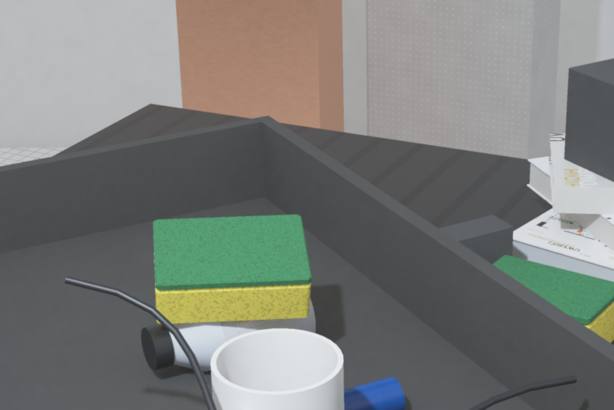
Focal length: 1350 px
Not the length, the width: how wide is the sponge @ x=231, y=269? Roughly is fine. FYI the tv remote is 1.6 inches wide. Somewhere near 4 inches.
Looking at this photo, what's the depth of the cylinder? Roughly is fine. Roughly 34 inches from the viewpoint.
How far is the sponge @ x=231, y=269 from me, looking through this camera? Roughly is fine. Close to 35 inches.
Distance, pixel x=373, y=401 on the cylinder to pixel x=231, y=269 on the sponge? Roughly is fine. About 5 inches apart.
